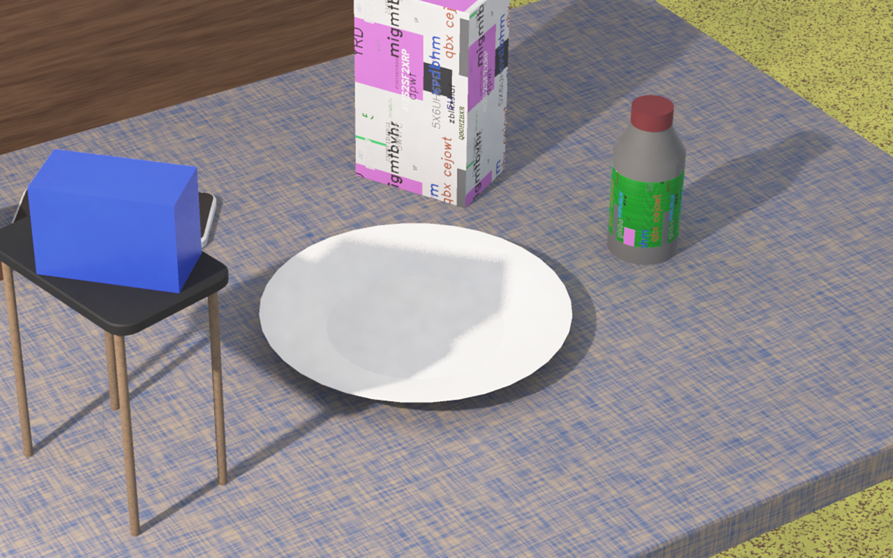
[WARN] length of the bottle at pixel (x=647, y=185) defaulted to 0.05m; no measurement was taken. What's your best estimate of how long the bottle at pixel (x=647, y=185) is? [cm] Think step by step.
Distance from the camera ~ 163.3 cm
Edges: (641, 264), (653, 95)
Apparent size = sqrt((653 - 641)**2 + (264 - 95)**2) = 169 px
Focal length ~ 2280 px
True size = distance from the camera * apparent size / focal length = 163.3 * 169 / 2280 = 12.1 cm
